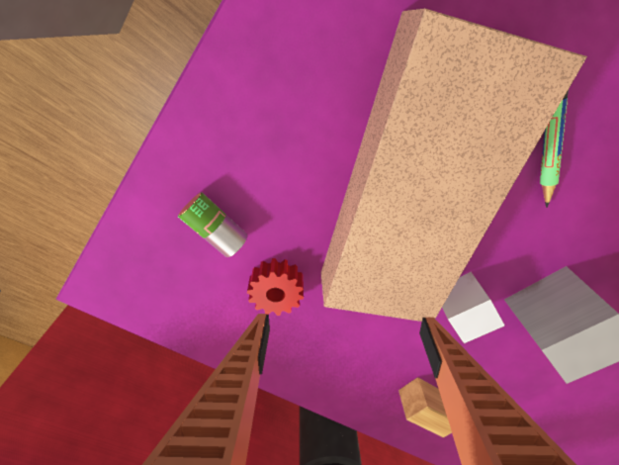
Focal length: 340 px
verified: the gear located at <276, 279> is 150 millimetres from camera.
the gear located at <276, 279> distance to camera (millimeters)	150
